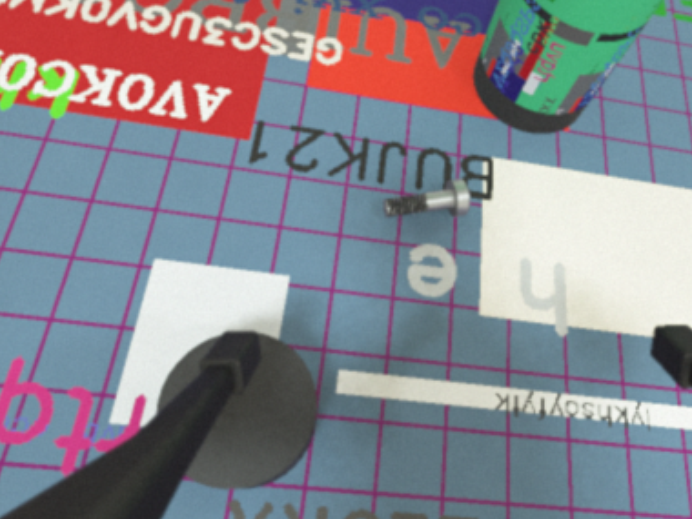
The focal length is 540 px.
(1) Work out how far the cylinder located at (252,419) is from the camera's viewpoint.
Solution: 158mm
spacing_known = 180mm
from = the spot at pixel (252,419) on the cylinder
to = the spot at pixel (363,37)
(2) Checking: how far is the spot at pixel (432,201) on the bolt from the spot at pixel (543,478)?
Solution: 109mm
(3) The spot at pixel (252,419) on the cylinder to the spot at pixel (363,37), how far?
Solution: 180mm
